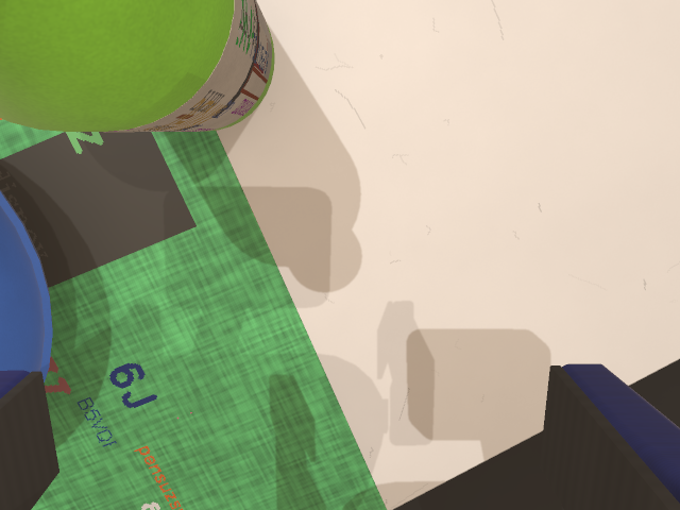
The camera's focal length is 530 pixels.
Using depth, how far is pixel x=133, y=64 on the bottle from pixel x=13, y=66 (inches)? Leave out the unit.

0.7

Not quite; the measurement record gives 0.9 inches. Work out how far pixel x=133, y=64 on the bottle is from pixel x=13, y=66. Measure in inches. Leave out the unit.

0.9

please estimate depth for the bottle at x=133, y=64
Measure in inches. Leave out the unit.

4.5

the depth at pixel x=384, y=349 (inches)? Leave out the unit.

13

